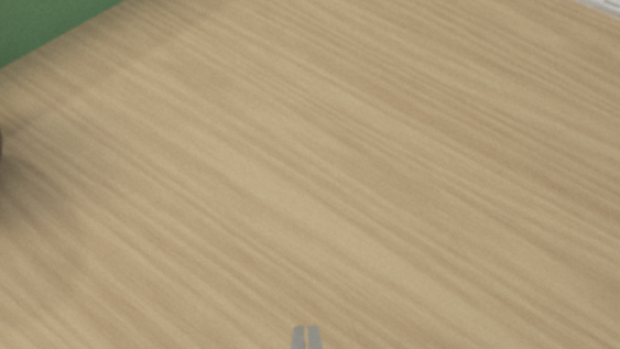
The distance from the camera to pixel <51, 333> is 21 cm.
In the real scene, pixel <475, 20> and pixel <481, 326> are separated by 19 cm, point to point.
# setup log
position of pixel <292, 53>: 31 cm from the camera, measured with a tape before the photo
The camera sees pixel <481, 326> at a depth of 23 cm.
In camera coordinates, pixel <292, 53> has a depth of 31 cm.
